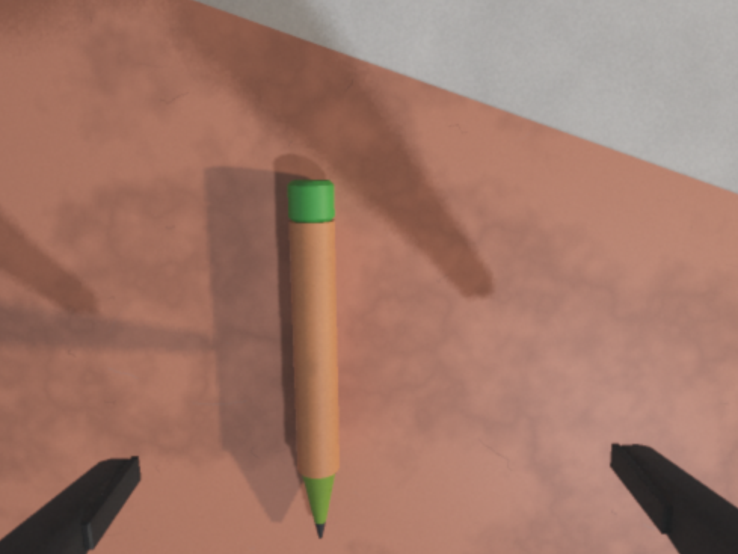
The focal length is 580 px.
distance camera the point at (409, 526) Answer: Roughly 16.5 centimetres
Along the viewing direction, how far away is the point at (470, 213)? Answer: Roughly 14.6 centimetres
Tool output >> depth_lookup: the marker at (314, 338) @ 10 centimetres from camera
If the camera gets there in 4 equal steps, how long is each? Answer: 2.5 centimetres
